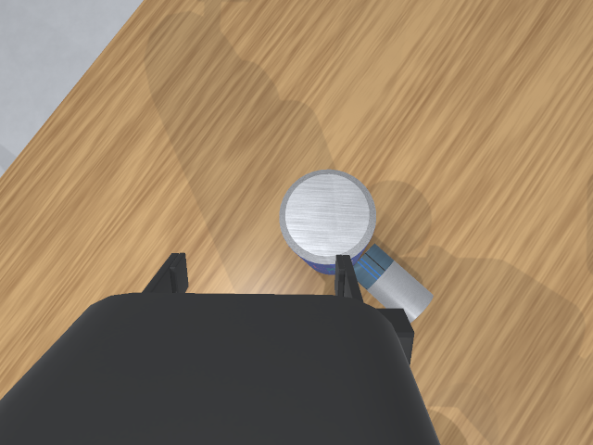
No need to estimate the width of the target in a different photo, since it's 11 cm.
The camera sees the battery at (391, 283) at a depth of 29 cm.
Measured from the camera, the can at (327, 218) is 20.2 cm away.
